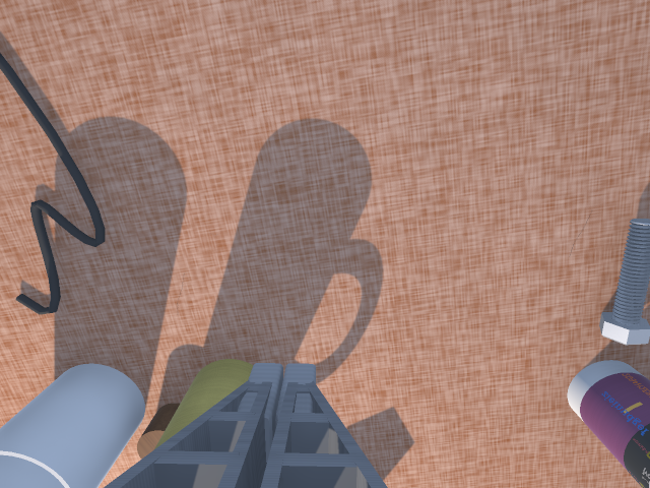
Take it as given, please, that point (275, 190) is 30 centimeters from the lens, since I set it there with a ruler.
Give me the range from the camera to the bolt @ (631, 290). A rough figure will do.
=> About 30 centimeters.
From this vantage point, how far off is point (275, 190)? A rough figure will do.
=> 30 centimeters.
